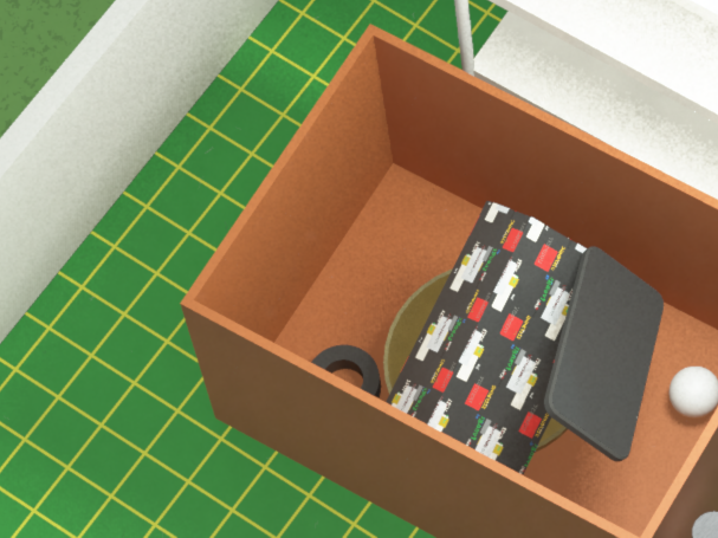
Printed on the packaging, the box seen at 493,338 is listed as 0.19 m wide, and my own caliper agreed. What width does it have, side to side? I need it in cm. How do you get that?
True size = 19.0 cm, as given
Answer: 19.0 cm
